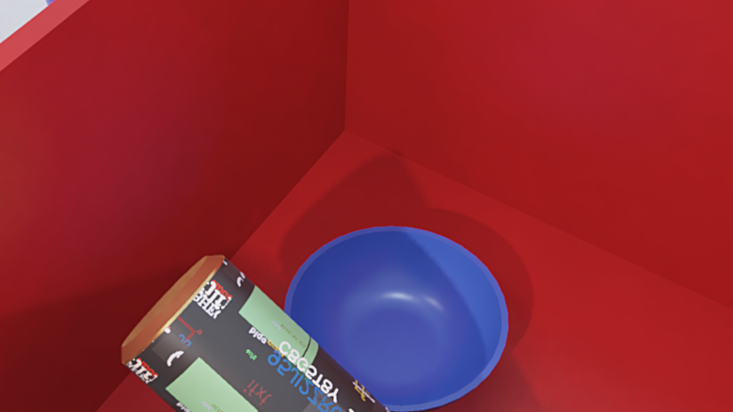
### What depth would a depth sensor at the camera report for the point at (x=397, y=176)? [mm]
Its depth is about 641 mm.

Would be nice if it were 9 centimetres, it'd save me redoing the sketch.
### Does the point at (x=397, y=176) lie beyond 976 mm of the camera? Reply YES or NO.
NO

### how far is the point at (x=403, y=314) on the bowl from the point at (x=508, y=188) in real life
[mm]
Estimated: 97 mm.

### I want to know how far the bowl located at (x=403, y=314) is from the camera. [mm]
It's about 575 mm away.

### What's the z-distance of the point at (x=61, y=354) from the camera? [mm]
I'd say 487 mm.

